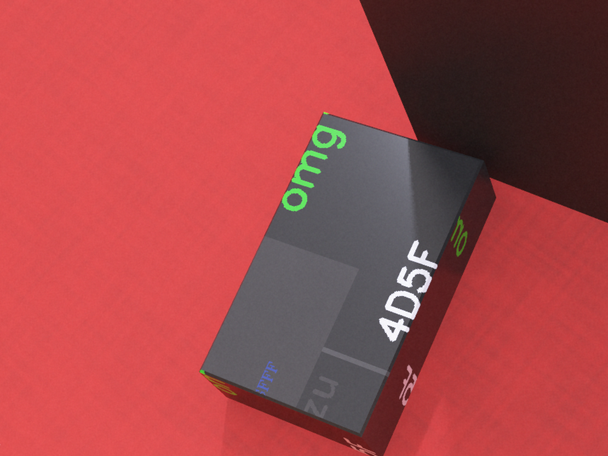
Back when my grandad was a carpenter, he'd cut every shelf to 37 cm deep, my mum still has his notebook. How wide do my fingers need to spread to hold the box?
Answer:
Close to 6.3 cm.
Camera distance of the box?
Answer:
I'd say 43.5 cm.
